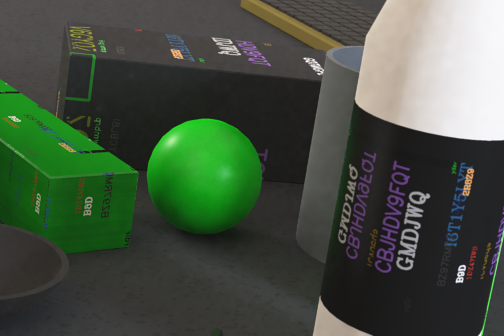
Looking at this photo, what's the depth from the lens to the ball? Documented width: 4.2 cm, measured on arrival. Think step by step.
Actual size ~ 4.2 cm (as stated)
Opposite edges: (163, 217), (245, 135)
Size in pixels = sqrt((245 - 163)**2 + (217 - 135)**2) = 116 px
Focal length ~ 1200 px
Distance from the camera = focal length * actual size / size in pixels = 1200 * 4.2 / 116 = 43.4 cm
